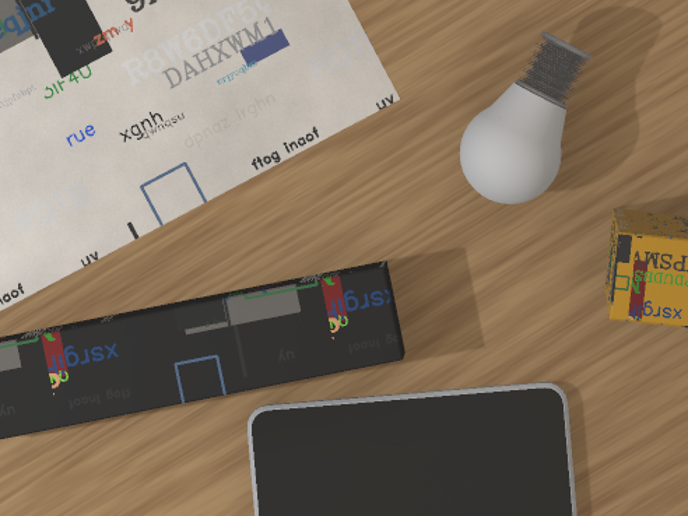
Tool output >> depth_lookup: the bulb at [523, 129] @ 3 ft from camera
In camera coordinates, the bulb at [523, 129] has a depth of 3 ft.
